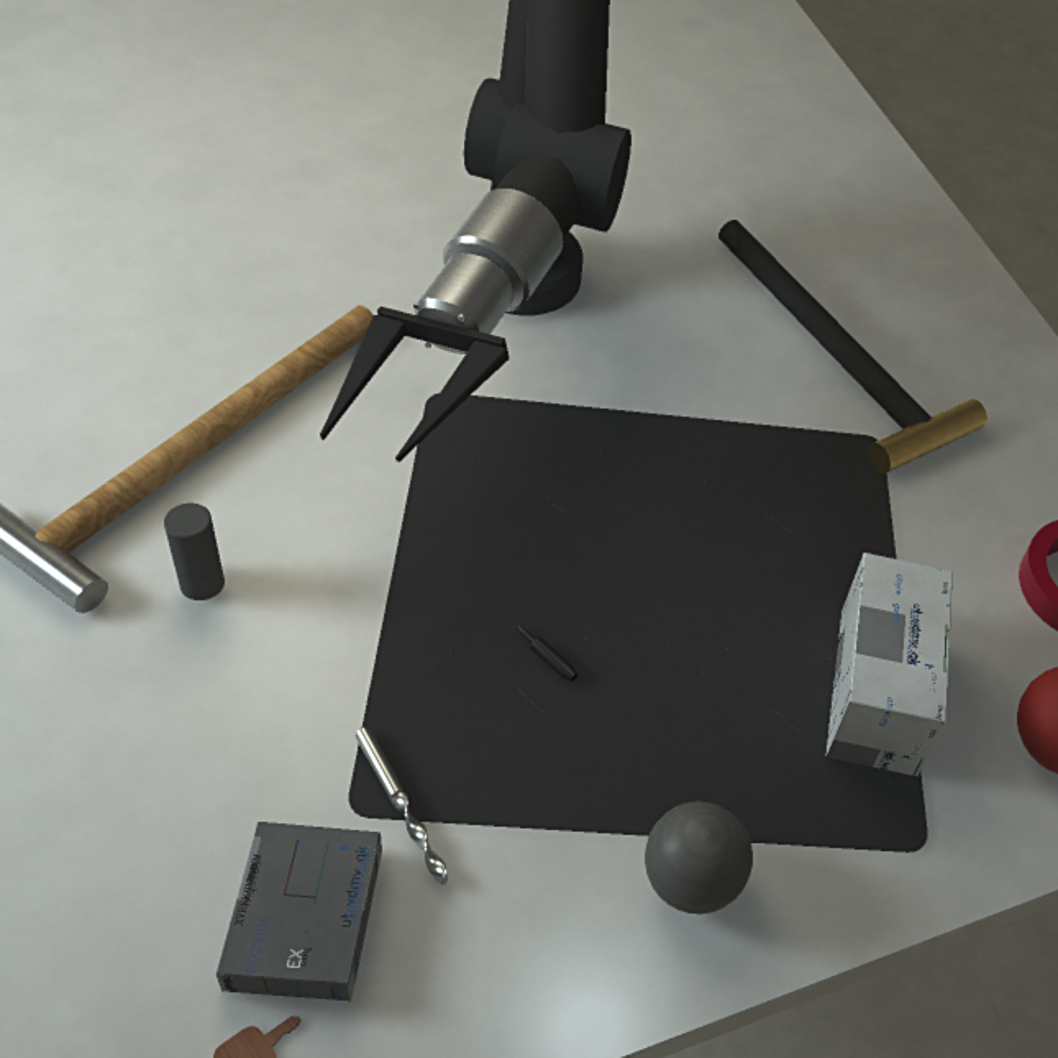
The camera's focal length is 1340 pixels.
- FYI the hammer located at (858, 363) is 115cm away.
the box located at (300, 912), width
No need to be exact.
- 8cm
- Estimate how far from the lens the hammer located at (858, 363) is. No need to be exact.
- 115cm
